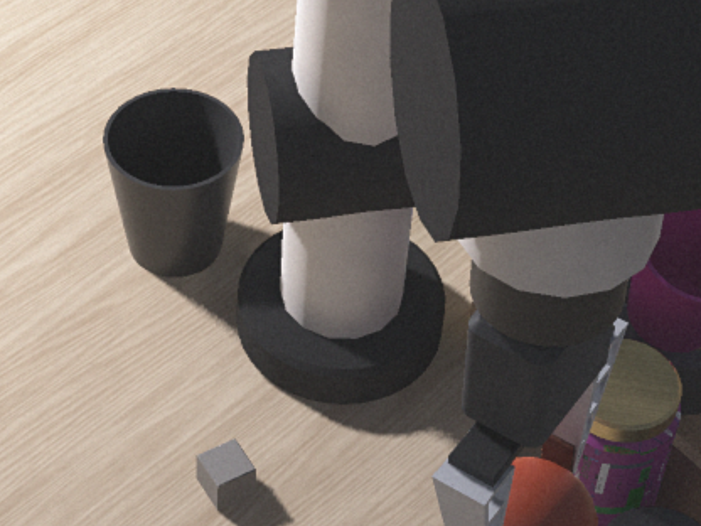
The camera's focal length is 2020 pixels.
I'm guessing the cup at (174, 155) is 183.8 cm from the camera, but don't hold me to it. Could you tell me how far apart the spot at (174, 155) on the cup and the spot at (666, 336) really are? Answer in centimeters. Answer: 34.4
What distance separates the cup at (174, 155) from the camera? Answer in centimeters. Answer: 133.7
